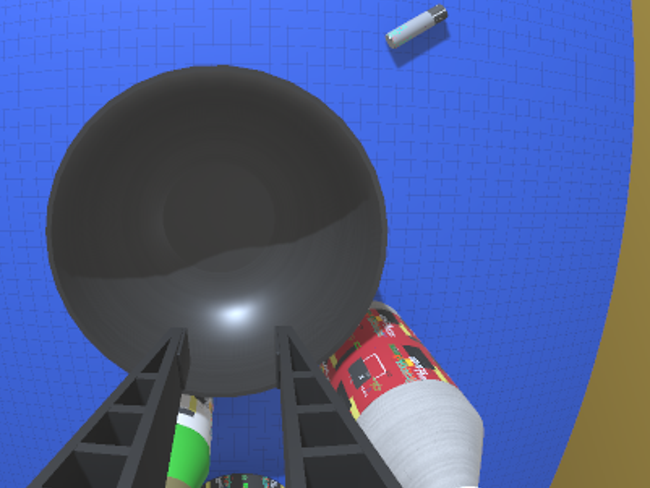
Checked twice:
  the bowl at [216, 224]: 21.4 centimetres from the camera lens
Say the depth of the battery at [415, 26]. 20.3 centimetres
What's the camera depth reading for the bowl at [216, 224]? 21.4 centimetres
